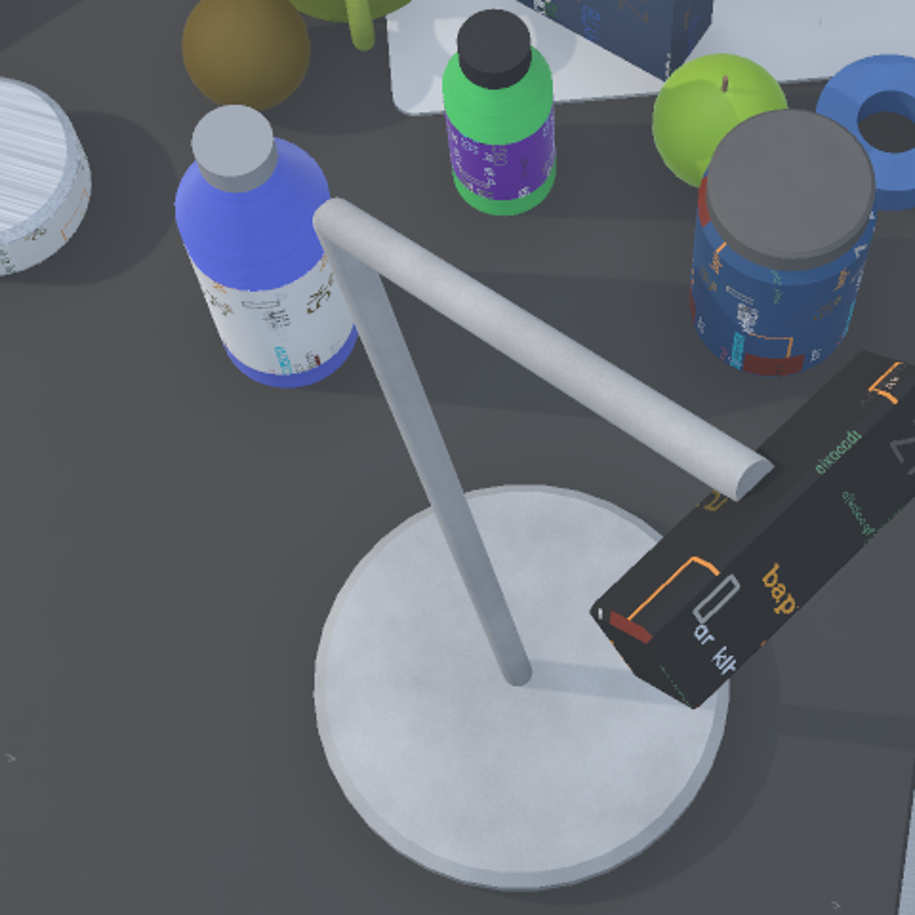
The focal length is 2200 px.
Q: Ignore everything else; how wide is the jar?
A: Around 6.9 centimetres, I'd say.
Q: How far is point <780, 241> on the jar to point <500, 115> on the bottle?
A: Somewhere around 13.8 centimetres.
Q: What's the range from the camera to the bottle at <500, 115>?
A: 90.8 centimetres, roughly.
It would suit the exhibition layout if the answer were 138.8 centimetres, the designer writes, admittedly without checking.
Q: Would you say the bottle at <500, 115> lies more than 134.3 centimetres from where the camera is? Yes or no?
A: no
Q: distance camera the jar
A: Looks like 85 centimetres.
